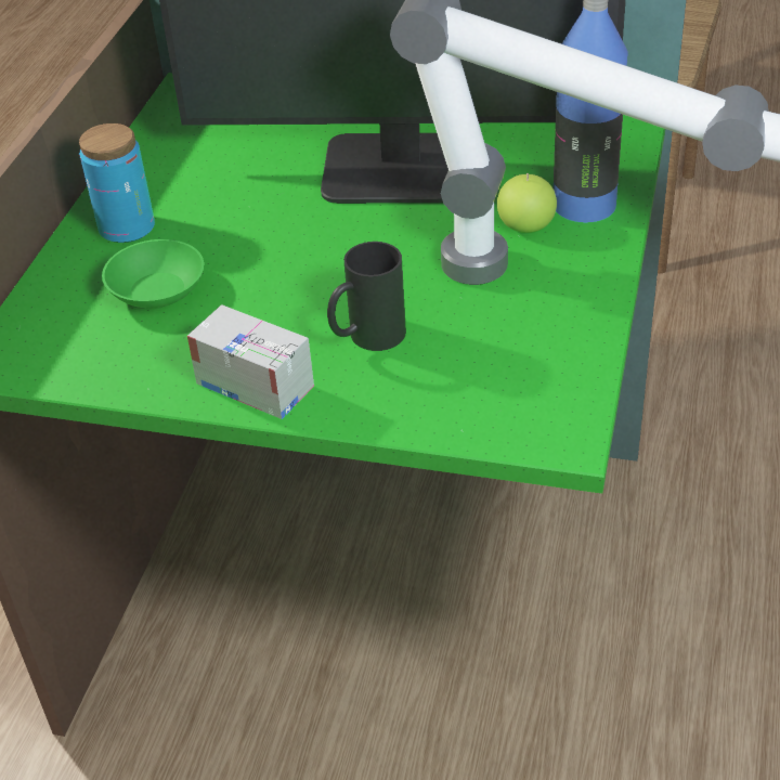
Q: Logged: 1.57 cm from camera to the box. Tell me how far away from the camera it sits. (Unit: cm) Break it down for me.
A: 1.57 cm can't be right, so I'll go by the picture.
Physical size ≈ 9.8 cm
Edges: (234, 399), (266, 322)
Size in the image = √((266 − 234)² + (399 − 322)²) = 83 px
Focal length ≈ 1340 px
Distance from the camera = focal length × physical size ÷ size in the image = 1340 × 9.8 ÷ 83 = 158.2 cm
